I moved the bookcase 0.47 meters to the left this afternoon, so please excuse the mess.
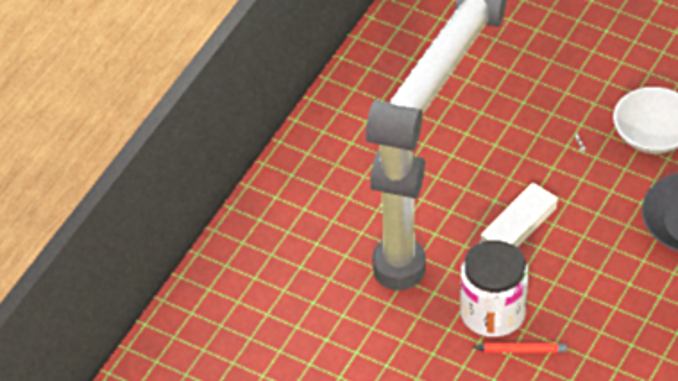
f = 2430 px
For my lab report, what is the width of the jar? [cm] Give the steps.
Distance from the camera: about 305.8 cm
Edges: (462, 287), (526, 287)
Size in pixels = 526 - 462 = 64 px
Real size = distance from the camera * size in pixels / focal length = 305.8 * 64 / 2430 = 8.1 cm
